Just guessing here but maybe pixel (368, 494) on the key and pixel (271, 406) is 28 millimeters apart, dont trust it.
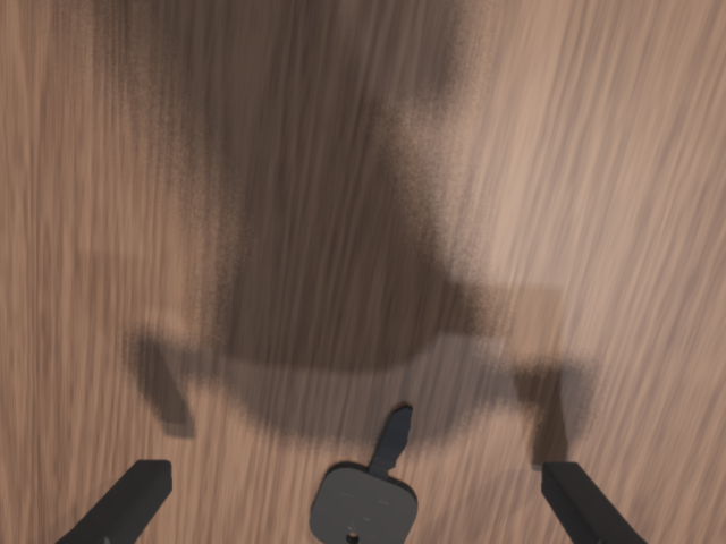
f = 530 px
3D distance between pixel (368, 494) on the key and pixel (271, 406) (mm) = 37
